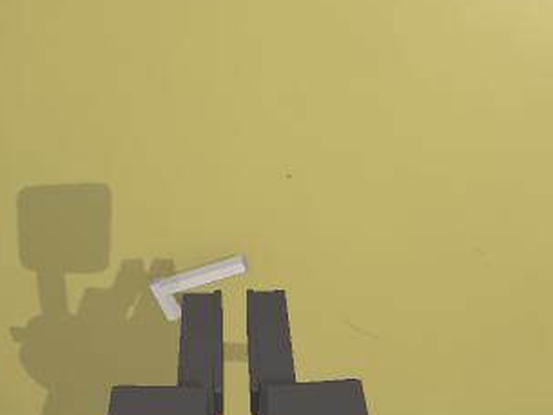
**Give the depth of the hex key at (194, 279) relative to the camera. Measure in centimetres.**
about 20.3 cm

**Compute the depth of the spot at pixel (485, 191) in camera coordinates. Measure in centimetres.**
about 17.7 cm

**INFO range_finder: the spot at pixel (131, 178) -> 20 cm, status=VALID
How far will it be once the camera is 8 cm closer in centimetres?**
12 cm

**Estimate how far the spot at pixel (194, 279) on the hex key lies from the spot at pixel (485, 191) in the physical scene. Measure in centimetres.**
about 12.9 cm

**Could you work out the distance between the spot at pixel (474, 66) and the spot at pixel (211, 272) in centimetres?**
about 13.7 cm

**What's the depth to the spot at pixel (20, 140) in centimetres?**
about 20.2 cm

